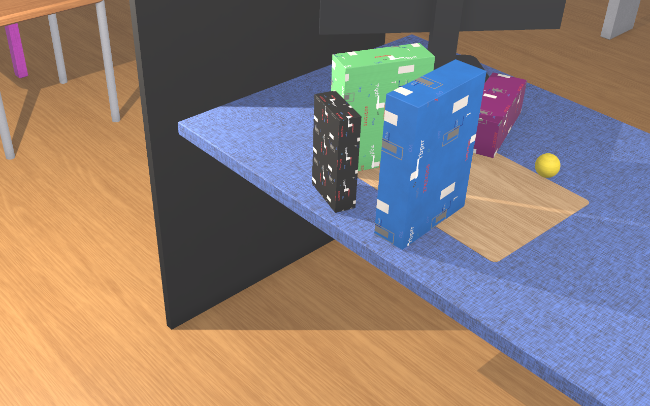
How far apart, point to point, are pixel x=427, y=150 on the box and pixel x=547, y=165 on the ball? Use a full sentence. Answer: Measured point to point, pixel x=427, y=150 on the box and pixel x=547, y=165 on the ball are 325 mm apart.
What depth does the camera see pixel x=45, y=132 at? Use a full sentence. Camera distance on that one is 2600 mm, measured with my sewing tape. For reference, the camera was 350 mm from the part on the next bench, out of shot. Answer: The z-distance from the camera to pixel x=45, y=132 is 2600 mm.
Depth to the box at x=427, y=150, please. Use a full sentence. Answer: Along the camera's viewing axis, the box at x=427, y=150 is 1103 mm out.
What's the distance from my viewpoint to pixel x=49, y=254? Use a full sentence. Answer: The distance from the camera to pixel x=49, y=254 is 2084 mm.
